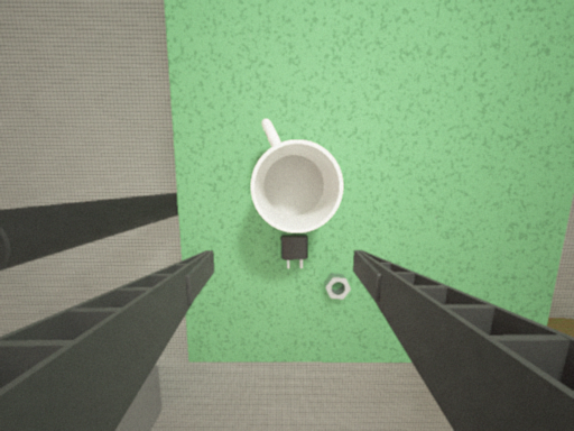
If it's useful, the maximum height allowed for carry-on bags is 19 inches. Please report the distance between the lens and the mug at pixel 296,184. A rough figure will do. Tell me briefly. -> Its depth is about 12 inches.
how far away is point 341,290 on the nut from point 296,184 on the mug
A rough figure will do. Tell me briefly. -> The distance is about 7 inches.
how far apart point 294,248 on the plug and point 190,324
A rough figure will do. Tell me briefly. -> Straight line: 8 inches.
